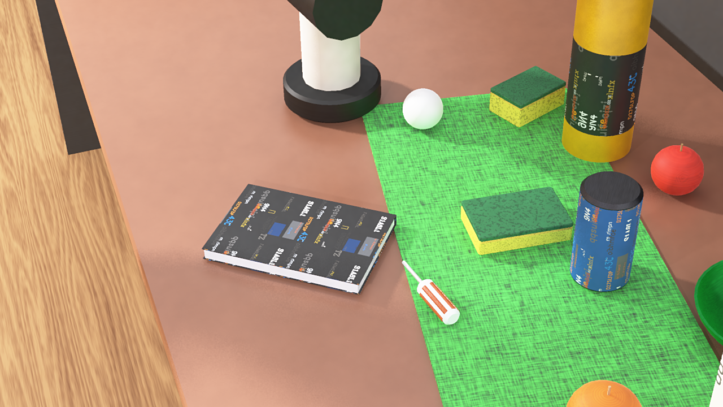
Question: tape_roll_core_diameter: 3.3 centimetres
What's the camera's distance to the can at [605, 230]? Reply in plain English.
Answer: Its depth is about 120.9 centimetres.

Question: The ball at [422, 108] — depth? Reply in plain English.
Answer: 148.4 centimetres, roughly.

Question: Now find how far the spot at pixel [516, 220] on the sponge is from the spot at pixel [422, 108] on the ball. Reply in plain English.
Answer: ~23.5 centimetres

